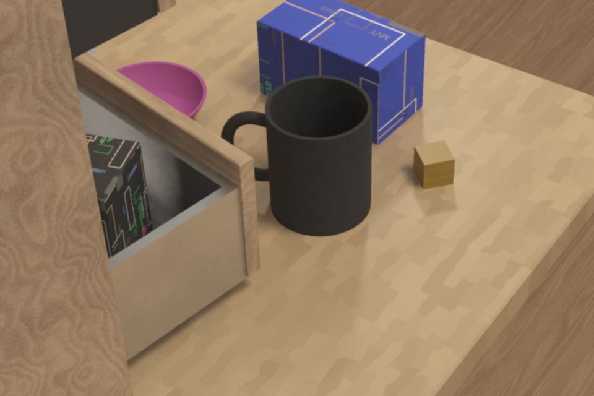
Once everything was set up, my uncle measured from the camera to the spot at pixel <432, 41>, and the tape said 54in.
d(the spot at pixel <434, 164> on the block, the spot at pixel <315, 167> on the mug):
6in
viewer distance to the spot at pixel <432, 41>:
54in
